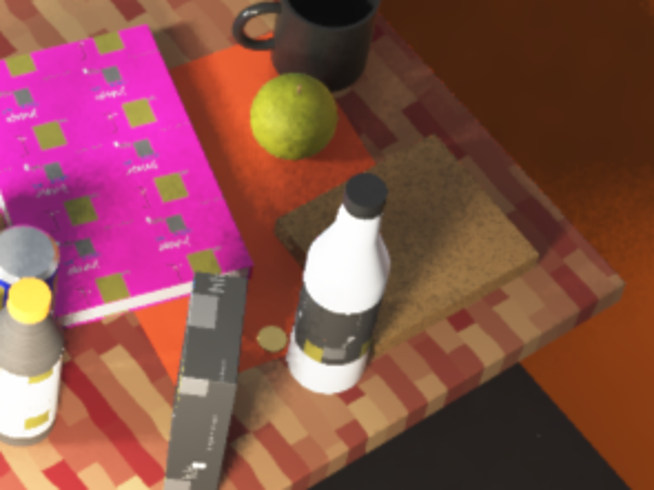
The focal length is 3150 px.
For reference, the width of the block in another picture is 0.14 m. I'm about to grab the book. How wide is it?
About 0.17 m.
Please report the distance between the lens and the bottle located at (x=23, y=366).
About 2.29 m.
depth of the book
About 2.49 m.
